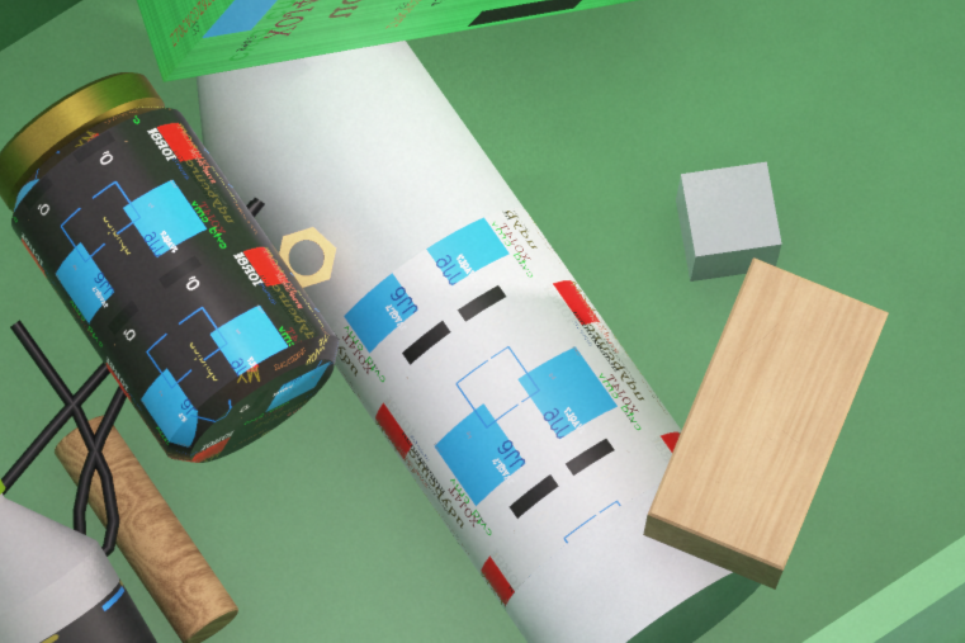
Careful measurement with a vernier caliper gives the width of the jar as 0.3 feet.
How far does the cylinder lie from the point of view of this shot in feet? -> About 9.7 feet.
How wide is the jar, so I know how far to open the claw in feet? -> 0.3 feet.
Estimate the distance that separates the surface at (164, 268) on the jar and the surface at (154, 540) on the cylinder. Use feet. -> About 0.6 feet.
